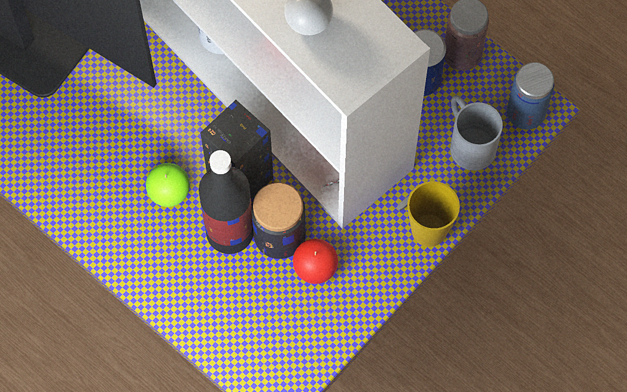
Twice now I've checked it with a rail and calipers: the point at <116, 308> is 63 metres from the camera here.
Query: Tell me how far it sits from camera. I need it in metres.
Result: About 3.52 metres, going by the photo. Is 63 metres a typo?
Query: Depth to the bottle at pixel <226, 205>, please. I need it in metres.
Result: 2.58 metres.
